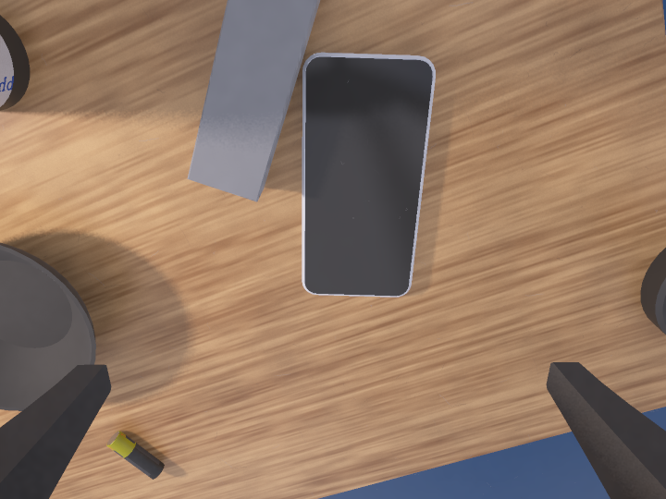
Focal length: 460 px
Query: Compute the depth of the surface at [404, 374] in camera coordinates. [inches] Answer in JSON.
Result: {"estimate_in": 14.2}
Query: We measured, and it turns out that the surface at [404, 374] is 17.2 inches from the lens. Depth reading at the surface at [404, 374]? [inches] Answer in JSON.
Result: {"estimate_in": 17.2}
